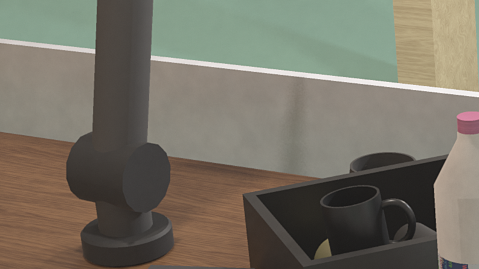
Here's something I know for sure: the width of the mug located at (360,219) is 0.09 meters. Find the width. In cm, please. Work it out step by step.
True size = 9.0 cm (as stated)
There's nothing to calculate: the width is 9.0 cm.
